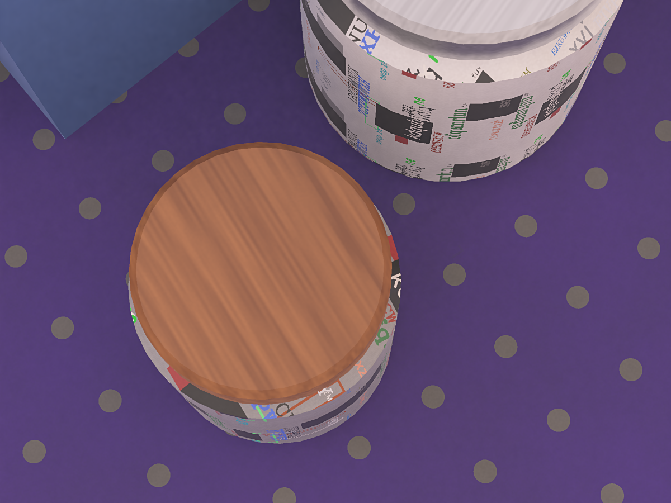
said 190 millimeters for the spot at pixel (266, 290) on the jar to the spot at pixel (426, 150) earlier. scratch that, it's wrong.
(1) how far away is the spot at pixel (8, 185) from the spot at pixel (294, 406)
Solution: 145 millimeters
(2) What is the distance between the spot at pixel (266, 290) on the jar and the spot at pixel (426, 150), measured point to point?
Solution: 90 millimeters
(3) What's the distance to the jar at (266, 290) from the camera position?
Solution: 359 millimeters
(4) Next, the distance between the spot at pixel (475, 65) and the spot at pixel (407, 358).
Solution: 119 millimeters
